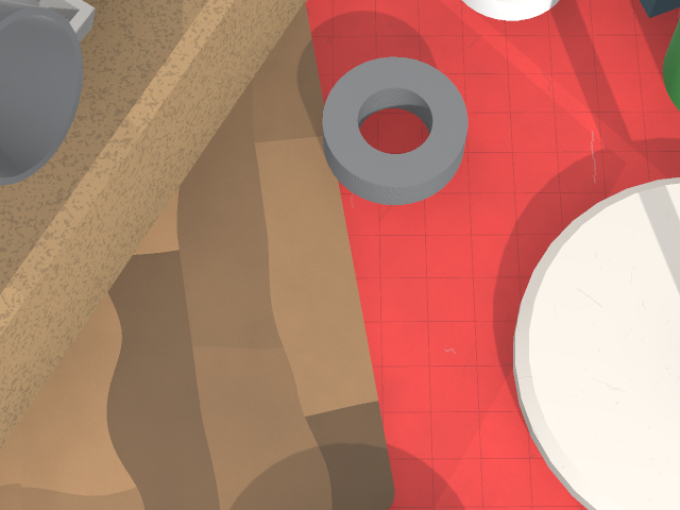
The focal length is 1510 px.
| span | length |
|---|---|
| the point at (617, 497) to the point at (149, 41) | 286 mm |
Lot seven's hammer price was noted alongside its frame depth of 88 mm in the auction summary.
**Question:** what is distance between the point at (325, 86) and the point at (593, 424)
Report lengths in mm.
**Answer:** 193

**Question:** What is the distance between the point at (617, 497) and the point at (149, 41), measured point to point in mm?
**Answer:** 286

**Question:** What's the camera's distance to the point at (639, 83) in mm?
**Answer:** 671

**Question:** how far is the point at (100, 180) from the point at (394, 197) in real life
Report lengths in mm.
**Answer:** 133

